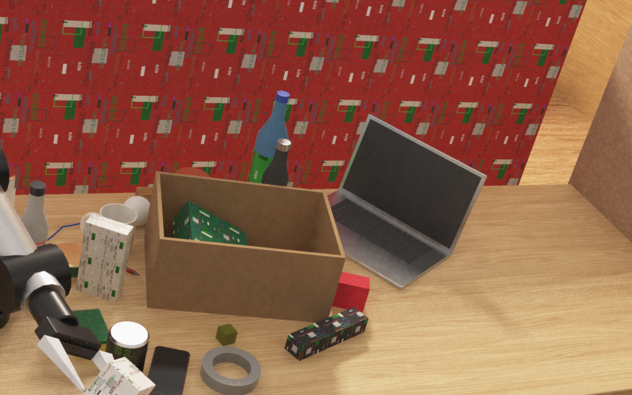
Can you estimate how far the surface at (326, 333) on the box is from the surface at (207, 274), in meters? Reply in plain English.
The Euclidean distance from the surface at (326, 333) on the box to the surface at (207, 274) measures 0.27 m.
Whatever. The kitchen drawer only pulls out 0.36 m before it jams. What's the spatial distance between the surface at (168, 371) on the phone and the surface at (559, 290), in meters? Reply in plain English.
The vector from the surface at (168, 371) on the phone to the surface at (559, 290) has a length of 1.05 m.
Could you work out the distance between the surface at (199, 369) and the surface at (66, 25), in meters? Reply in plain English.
Taking depth into account, the surface at (199, 369) and the surface at (66, 25) are 0.92 m apart.
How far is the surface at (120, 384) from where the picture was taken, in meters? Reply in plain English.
The surface at (120, 384) is at a depth of 1.75 m.
